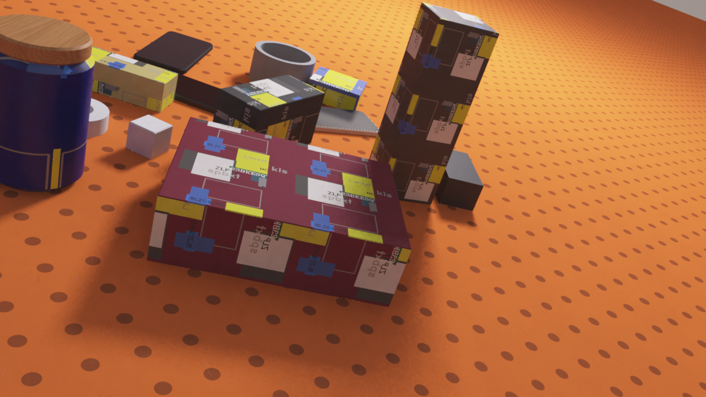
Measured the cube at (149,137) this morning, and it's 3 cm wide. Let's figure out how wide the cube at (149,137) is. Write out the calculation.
Actual size = 3.0 cm (your figure)
No estimate is needed, so the answer is 3.0 cm.
